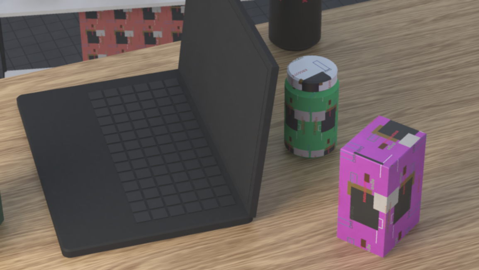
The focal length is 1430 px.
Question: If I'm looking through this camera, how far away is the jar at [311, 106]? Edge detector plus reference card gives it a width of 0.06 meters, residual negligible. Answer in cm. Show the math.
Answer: Real size ≈ 6.0 cm (given)
Opposite edges: (284, 106), (338, 107)
Size in the image = √((338 − 284)² + (107 − 106)²) = 54 px
Distance from the camera = focal length × real size / size in the image = 1430 × 6.0 / 54 = 158.9 cm
